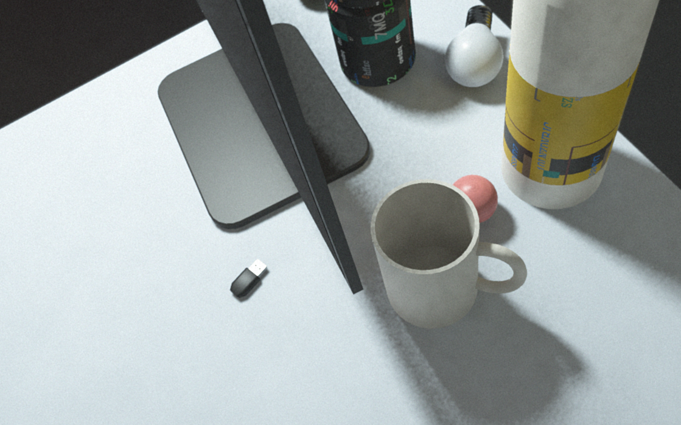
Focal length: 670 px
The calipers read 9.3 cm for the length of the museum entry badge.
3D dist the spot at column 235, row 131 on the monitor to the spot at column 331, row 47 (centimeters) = 14
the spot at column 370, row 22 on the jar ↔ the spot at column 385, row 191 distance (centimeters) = 15
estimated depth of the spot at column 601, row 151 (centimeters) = 53
